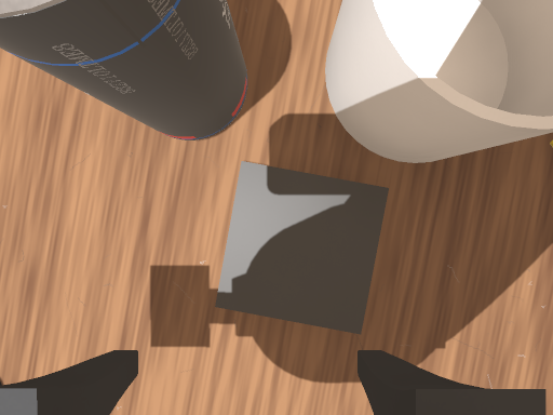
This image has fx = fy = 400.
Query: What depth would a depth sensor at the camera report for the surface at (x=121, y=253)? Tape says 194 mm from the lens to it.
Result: 194 mm
